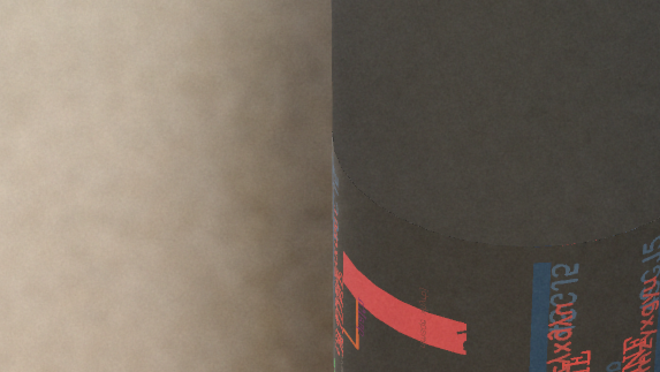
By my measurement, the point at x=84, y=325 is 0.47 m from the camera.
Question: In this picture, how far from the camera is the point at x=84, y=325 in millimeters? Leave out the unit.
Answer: 470

